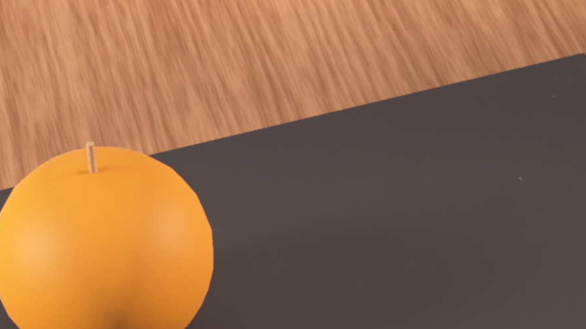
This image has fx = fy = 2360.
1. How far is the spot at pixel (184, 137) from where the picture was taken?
86 centimeters.
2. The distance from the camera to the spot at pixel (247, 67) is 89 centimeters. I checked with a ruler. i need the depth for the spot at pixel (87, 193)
71 centimeters.
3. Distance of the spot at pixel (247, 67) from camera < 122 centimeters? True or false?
True.
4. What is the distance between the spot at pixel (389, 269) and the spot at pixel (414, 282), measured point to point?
1 centimeter.
